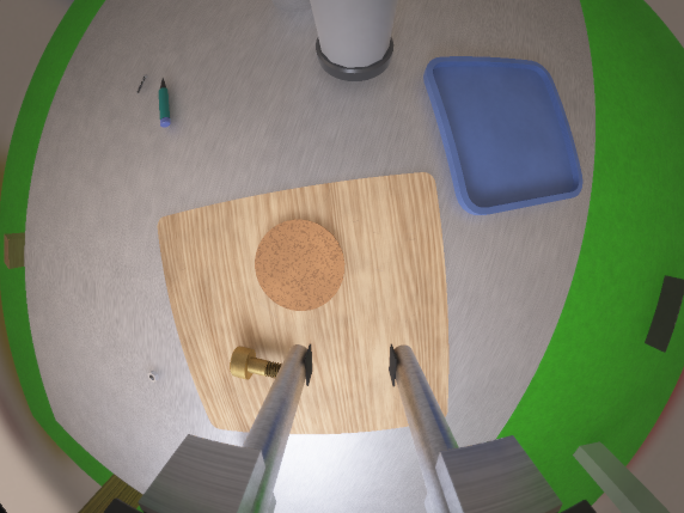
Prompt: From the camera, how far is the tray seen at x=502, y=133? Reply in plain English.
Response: It's about 25.5 cm away.

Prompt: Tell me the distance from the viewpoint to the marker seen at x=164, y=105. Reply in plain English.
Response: The camera is 26.4 cm from the marker seen at x=164, y=105.

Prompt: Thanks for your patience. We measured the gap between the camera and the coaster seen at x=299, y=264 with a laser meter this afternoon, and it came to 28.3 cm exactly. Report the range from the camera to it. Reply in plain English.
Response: It's 28.3 cm away.

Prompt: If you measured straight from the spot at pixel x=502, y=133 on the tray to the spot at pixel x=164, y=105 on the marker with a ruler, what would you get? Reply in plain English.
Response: Straight line: 43.2 cm.

